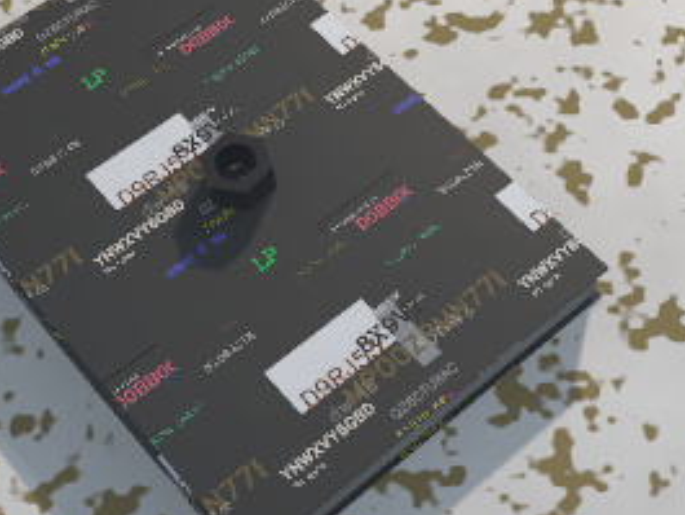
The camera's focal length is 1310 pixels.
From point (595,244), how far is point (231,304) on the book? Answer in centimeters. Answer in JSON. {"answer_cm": 11}
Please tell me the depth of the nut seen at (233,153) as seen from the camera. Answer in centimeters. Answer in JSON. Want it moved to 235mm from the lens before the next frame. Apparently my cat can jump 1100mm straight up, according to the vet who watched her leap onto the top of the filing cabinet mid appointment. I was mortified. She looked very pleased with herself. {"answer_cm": 38.5}
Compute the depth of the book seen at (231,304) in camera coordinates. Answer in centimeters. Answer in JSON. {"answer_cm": 36.6}
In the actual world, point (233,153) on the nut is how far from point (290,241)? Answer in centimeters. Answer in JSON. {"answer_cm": 3.2}
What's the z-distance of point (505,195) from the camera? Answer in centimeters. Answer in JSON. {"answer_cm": 37.9}
